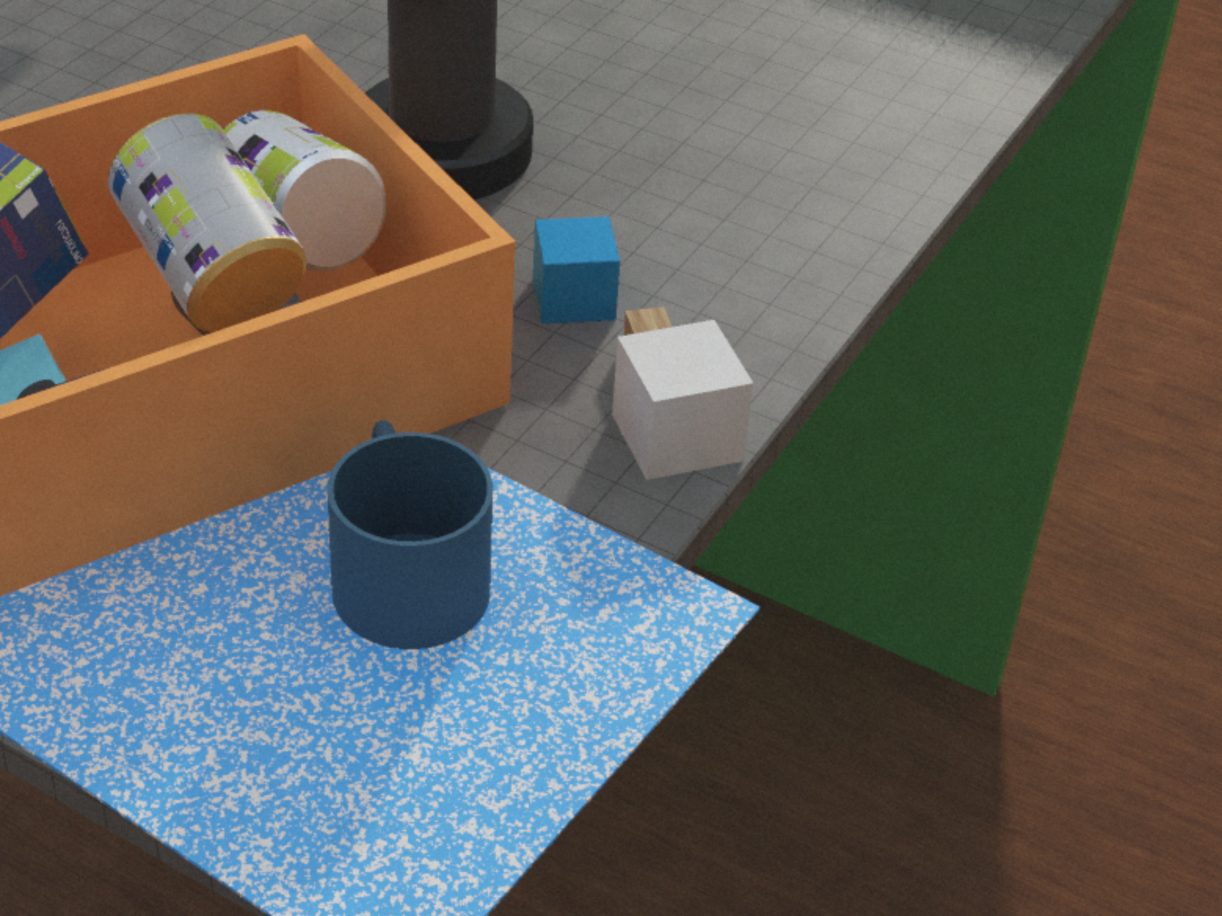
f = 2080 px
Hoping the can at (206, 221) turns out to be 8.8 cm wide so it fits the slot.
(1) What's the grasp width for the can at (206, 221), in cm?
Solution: 7.2
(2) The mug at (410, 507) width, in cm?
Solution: 8.3
